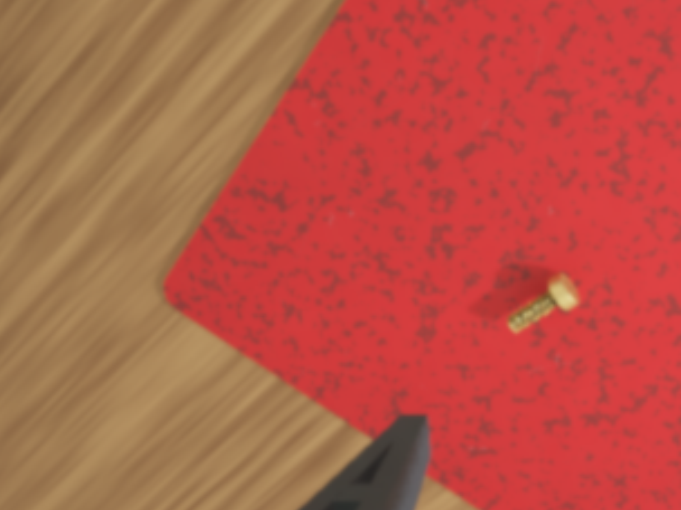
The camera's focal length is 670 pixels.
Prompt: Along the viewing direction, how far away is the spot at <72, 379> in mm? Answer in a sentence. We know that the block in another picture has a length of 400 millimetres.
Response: The depth of the spot at <72, 379> is 284 millimetres.

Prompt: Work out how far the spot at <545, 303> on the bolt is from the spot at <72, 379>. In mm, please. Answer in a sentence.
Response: Taking depth into account, the spot at <545, 303> on the bolt and the spot at <72, 379> are 172 millimetres apart.

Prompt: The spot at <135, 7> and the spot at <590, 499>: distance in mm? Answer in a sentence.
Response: The spot at <135, 7> and the spot at <590, 499> are 215 millimetres apart.

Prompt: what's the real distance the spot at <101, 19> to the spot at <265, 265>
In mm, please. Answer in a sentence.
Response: Measured in 3D, the distance from the spot at <101, 19> to the spot at <265, 265> is 86 millimetres.

